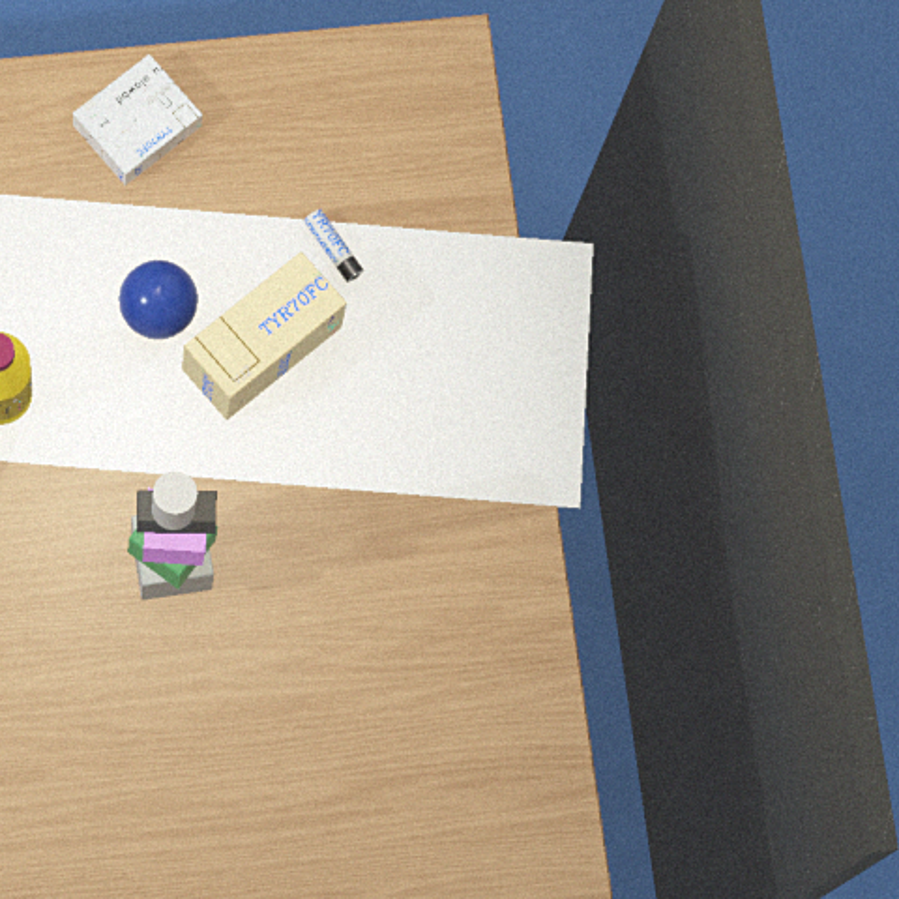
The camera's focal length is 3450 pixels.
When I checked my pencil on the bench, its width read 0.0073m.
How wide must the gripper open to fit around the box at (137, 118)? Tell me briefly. That'd be about 0.09m.
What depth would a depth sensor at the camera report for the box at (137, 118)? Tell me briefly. Looks like 2.92m.
